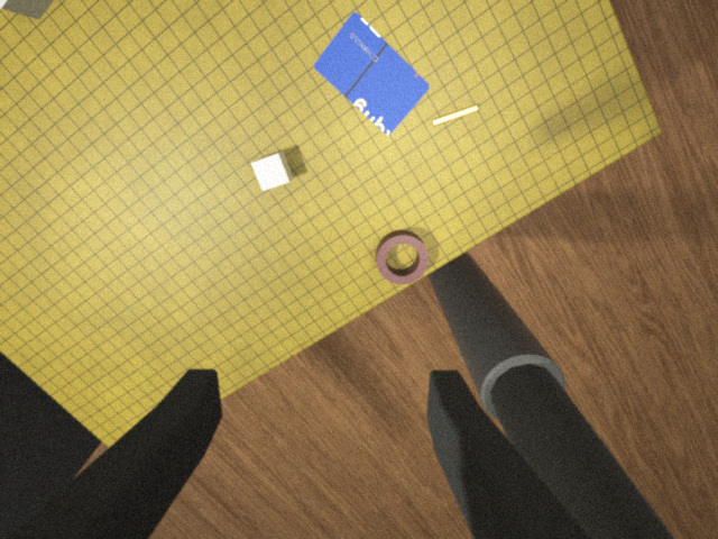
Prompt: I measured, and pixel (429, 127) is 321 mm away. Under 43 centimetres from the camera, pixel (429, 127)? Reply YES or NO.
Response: YES

